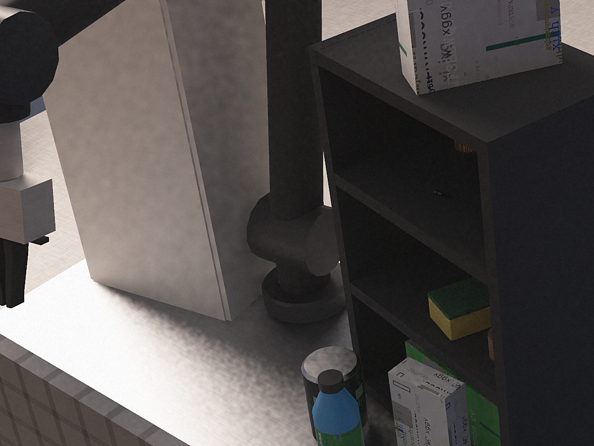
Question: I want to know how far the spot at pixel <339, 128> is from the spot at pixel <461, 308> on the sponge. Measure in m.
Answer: 0.25

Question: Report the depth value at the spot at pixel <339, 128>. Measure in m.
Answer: 1.6

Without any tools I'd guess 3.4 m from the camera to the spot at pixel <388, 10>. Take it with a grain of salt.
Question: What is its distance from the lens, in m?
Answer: 5.12

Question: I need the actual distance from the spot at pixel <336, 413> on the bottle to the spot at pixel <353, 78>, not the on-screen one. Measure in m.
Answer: 0.39

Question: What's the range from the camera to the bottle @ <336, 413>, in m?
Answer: 1.58

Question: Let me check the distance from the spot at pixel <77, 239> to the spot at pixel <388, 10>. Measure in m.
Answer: 1.72

